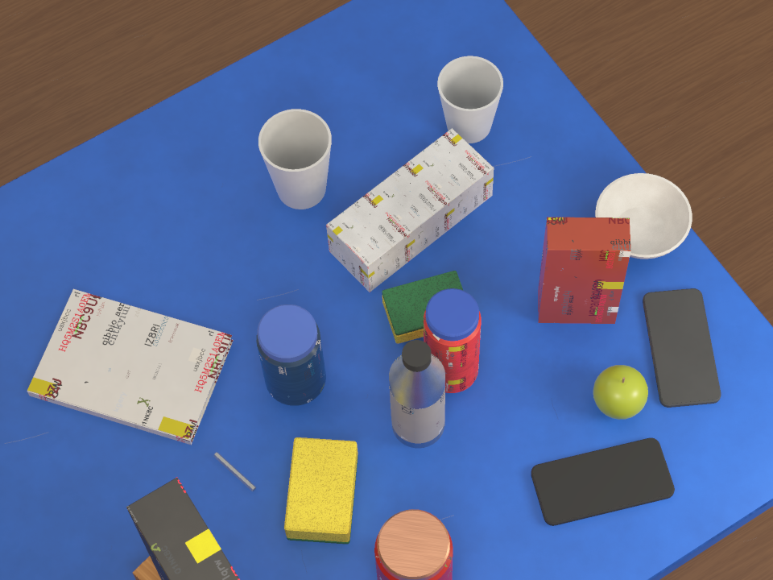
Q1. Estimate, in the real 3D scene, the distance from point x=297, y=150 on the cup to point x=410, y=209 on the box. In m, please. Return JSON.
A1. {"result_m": 0.17}

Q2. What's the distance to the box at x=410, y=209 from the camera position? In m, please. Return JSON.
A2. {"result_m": 1.95}

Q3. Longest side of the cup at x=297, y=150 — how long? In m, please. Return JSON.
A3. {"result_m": 0.12}

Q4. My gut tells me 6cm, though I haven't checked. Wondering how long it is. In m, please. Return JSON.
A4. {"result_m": 0.12}

